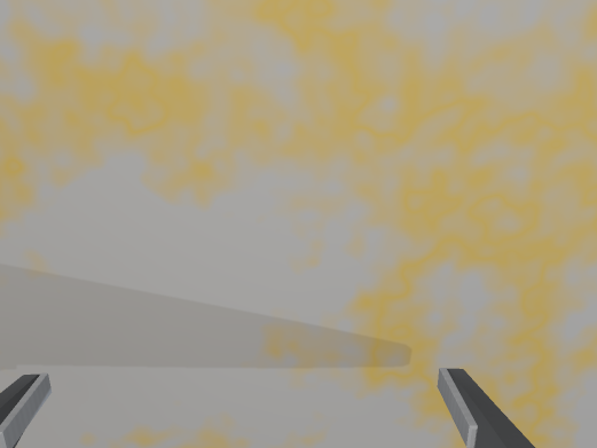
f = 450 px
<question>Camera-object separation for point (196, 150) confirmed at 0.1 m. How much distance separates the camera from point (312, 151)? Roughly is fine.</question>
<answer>0.1 m.</answer>
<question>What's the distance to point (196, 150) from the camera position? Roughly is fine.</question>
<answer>0.1 m.</answer>
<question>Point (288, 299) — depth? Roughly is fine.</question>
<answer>0.12 m.</answer>
